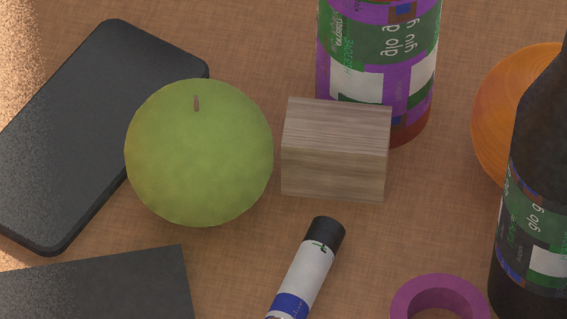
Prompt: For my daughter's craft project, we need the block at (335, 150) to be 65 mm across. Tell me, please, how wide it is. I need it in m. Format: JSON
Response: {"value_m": 0.054}

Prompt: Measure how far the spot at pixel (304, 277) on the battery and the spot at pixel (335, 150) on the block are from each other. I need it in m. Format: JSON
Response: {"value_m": 0.067}

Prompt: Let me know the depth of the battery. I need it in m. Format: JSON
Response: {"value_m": 0.895}

